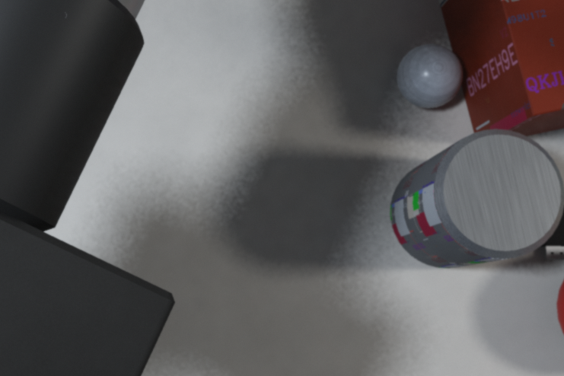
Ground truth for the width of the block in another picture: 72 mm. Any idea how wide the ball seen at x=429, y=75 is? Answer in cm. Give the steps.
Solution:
Distance from the camera ≈ 57.3 cm
Edges: (406, 99), (452, 52)
Size in the image = √((452 − 406)² + (99 − 52)²) = 66 px
Focal length ≈ 870 px
True size = distance from the camera × size in the image ÷ focal length = 57.3 × 66 ÷ 870 = 4.3 cm
